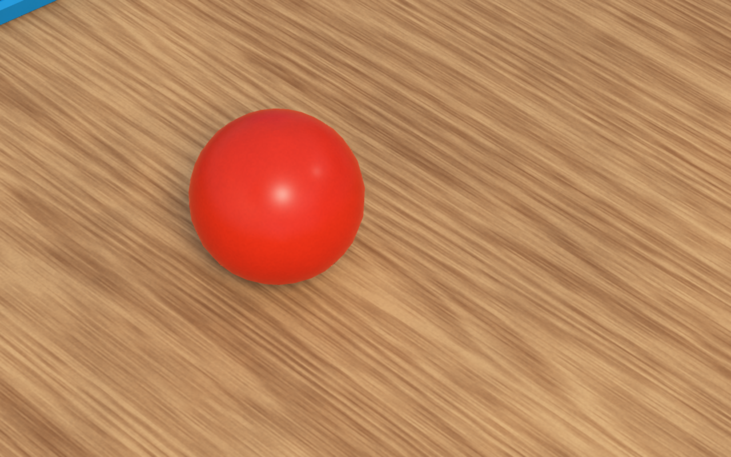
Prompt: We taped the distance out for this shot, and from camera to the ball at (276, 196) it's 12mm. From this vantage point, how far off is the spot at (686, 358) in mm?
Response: Approx. 440mm

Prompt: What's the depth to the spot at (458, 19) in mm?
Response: Approx. 523mm

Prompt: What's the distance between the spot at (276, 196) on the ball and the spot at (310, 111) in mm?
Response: Approx. 78mm

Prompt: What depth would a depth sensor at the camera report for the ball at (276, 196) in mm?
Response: 12mm can't be right. It looks like about 421mm.

